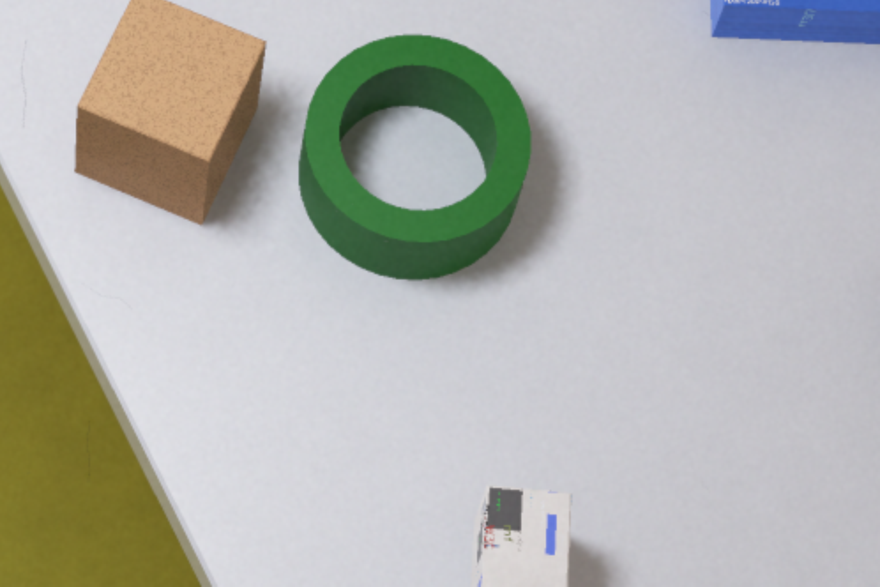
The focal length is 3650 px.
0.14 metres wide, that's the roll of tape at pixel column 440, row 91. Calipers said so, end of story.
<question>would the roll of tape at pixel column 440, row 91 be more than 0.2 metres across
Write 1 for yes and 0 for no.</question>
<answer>0</answer>
